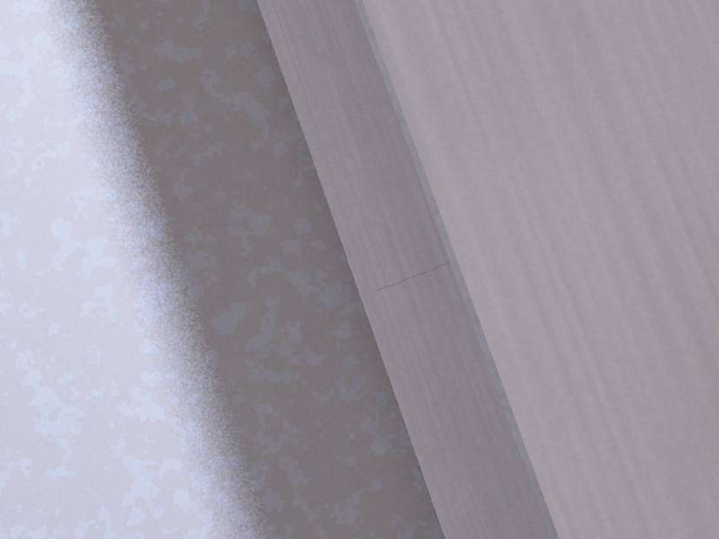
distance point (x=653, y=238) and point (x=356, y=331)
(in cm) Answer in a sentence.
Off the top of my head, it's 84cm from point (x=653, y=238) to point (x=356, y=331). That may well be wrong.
In the real scene, point (x=653, y=238) and point (x=356, y=331) are separated by 29cm, point to point.
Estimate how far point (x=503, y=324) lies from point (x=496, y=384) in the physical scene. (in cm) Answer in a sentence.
The Euclidean distance from point (x=496, y=384) to point (x=503, y=324) measures 0.9cm.
